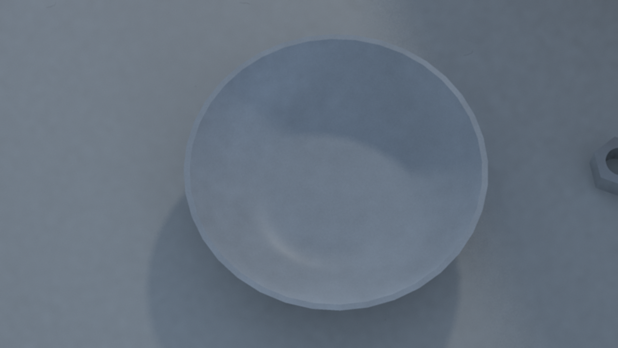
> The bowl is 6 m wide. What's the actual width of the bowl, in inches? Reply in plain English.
Roughly 6 inches. The 6 m figure must have the wrong number or unit.
